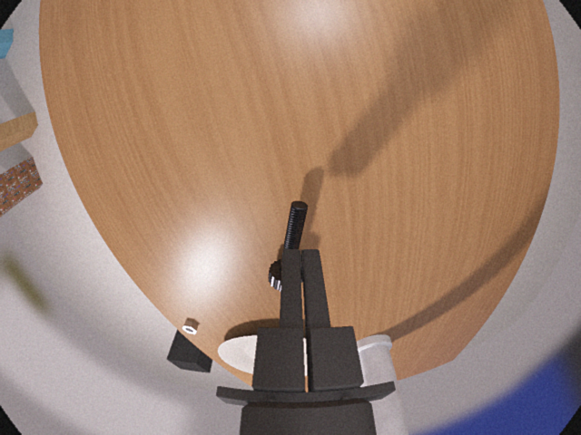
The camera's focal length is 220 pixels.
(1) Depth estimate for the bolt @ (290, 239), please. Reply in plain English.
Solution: Estimated at 20.2 cm.
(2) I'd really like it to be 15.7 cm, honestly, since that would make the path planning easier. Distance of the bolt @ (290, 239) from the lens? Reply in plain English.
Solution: Estimated at 20.2 cm.
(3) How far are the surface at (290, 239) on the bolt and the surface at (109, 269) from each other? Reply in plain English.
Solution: About 221.1 cm.
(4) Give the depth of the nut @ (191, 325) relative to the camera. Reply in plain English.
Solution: 32.7 cm from the camera.
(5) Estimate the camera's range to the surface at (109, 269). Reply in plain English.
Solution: 149.7 cm, roughly.
